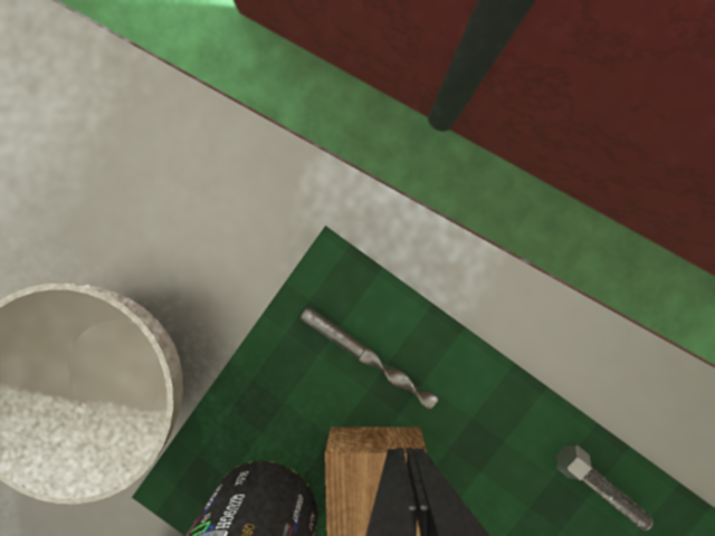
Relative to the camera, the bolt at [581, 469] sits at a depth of 216 millimetres.
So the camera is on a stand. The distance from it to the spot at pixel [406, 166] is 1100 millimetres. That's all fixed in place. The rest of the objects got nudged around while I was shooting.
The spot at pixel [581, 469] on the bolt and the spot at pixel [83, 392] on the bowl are 291 millimetres apart.
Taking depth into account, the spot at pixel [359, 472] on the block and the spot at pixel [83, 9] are 1465 millimetres apart.
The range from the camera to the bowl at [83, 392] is 235 millimetres.
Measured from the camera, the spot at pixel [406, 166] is 1100 millimetres away.
